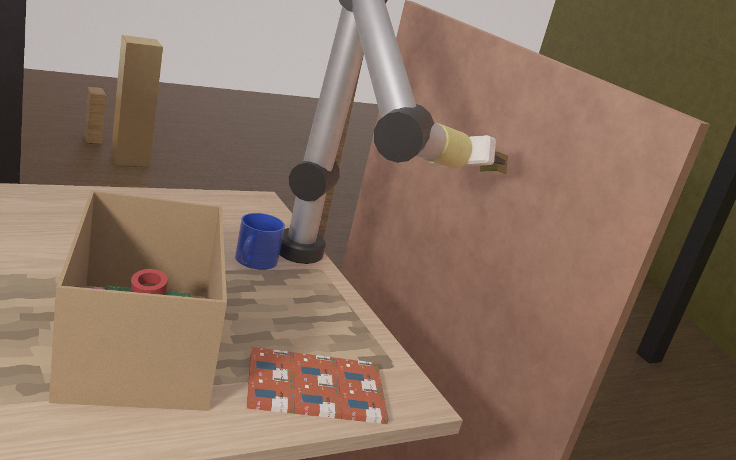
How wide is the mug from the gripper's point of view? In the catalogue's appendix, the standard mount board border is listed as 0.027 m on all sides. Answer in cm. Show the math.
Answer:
Distance ≈ 136.3 cm
Endpoints: (238, 237), (280, 244)
Apparent span = √((280 − 238)² + (244 − 237)²) = 43 px
Focal length ≈ 730 px
True span = distance × apparent span / focal length = 136.3 × 43 / 730 = 8.0 cm
